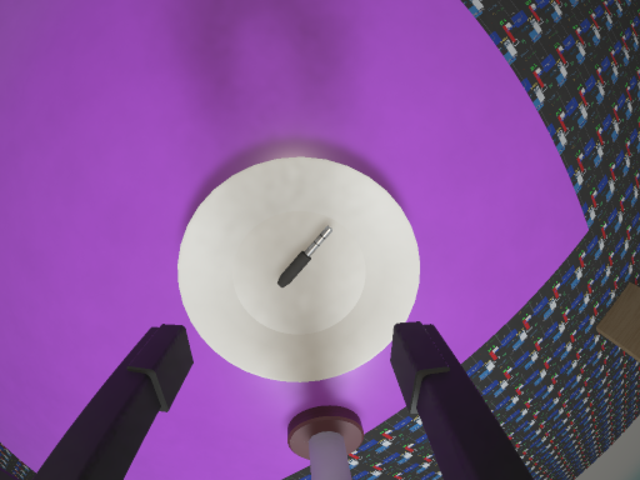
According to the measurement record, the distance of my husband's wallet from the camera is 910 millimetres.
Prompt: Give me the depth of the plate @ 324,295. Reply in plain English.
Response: Relative to the camera, the plate @ 324,295 sits at a depth of 276 millimetres.

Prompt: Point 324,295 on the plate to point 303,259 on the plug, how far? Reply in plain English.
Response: Point 324,295 on the plate and point 303,259 on the plug are 44 millimetres apart.

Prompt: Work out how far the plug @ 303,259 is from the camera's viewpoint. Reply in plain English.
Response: Along the camera's viewing axis, the plug @ 303,259 is 254 millimetres out.

